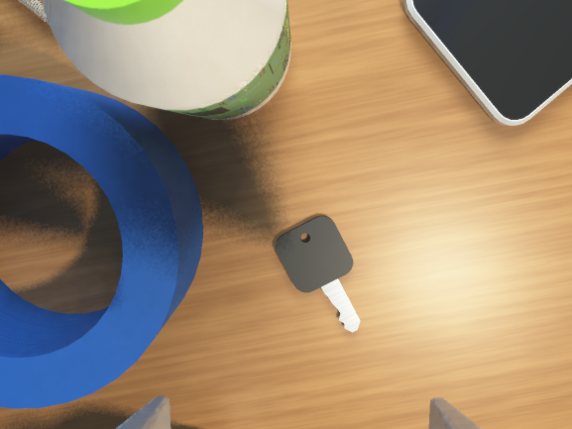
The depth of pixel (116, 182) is 182 millimeters.
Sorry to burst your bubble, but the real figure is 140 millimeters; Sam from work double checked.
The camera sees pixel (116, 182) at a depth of 140 millimeters.
